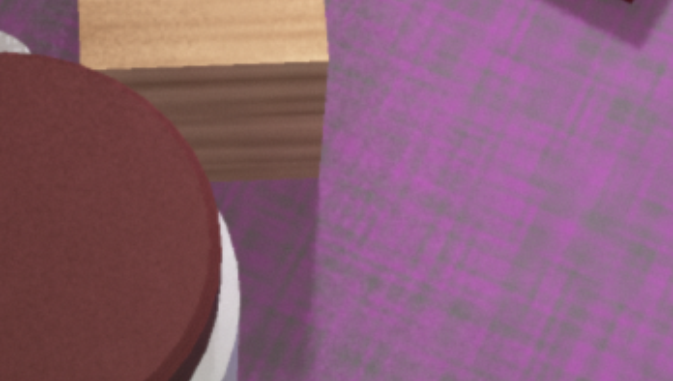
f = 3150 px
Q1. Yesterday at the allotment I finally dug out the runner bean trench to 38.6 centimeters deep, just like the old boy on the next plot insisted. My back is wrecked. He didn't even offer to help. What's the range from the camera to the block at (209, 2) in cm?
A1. About 60.4 centimeters.

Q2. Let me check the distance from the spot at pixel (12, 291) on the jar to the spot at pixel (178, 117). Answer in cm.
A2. About 12 centimeters.

